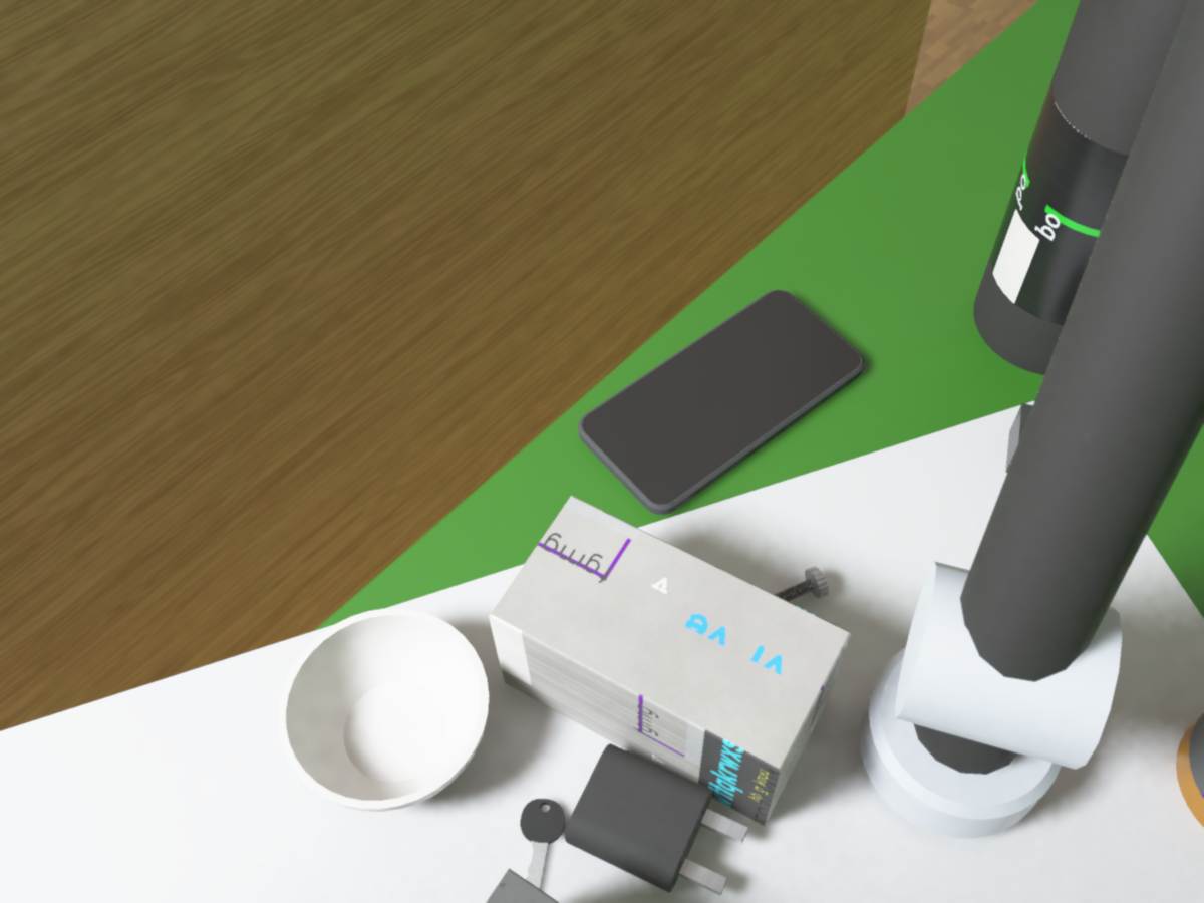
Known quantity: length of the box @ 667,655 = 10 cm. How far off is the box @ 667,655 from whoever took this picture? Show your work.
Physical size = 10.0 cm (from the question)
Edge pixels: (513, 580), (810, 731)
Size in pixels = sqrt((810 - 513)**2 + (731 - 580)**2) = 333 px
Focal length ~ 1240 px
Depth = focal length * physical size / size in pixels = 1240 * 10.0 / 333 = 37.2 cm
